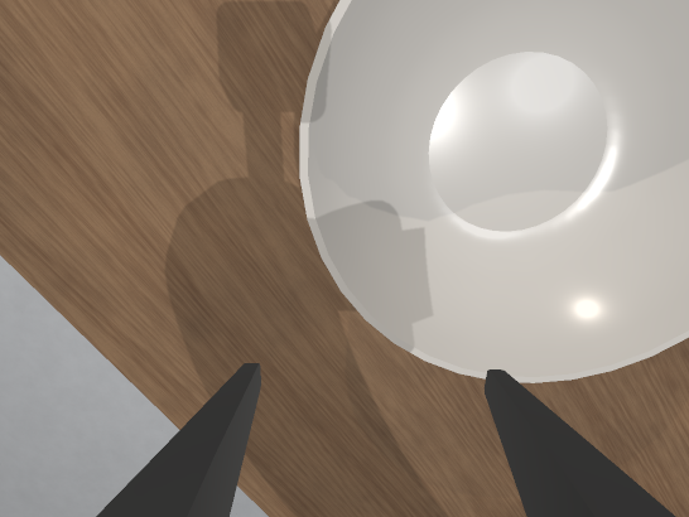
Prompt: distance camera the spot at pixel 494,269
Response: Approx. 0.196 m

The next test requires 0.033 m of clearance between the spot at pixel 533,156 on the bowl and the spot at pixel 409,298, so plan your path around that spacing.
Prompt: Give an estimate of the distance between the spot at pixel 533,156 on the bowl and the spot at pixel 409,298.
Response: Approx. 0.083 m

